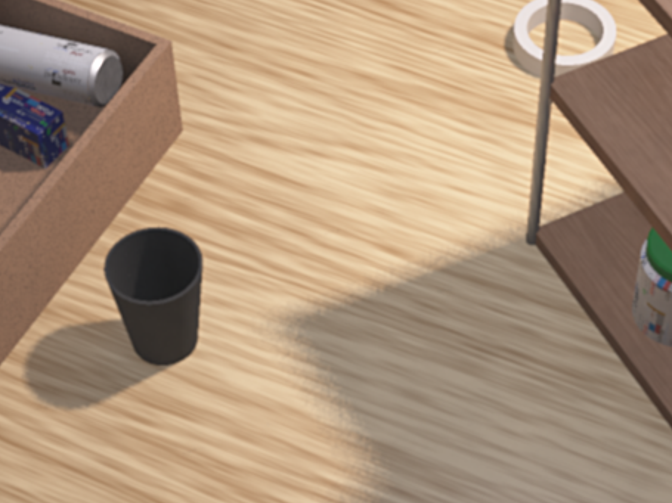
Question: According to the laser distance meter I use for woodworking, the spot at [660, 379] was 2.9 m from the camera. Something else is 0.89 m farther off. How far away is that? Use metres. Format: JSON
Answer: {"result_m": 3.79}

